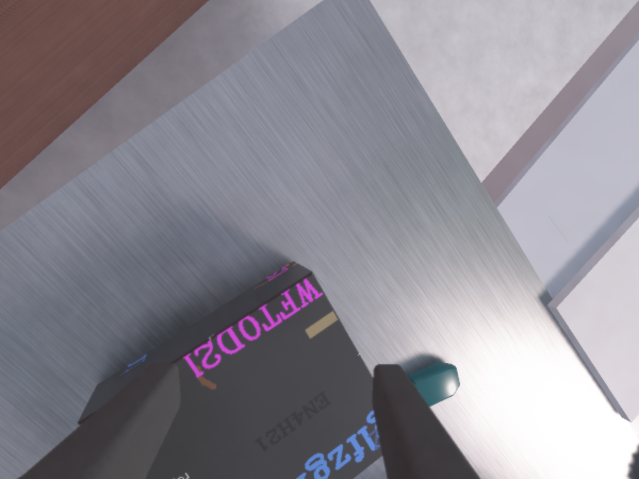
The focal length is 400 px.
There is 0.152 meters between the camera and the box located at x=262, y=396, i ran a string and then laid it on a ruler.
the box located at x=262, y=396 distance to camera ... 0.152 meters
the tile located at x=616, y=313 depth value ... 0.242 meters
